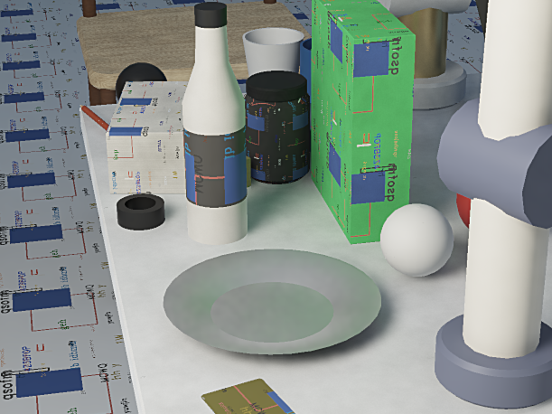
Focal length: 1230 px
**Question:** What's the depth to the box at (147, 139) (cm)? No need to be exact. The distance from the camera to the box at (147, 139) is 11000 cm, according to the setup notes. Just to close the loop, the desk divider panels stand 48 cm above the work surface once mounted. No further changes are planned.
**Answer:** It looks closer to 130 cm, so I'd double-check that 11000 cm.

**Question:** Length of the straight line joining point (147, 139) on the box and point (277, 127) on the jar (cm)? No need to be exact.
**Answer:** 14 cm

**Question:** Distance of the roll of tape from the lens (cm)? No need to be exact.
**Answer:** 124 cm

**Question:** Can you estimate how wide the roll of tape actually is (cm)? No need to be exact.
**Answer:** 5 cm

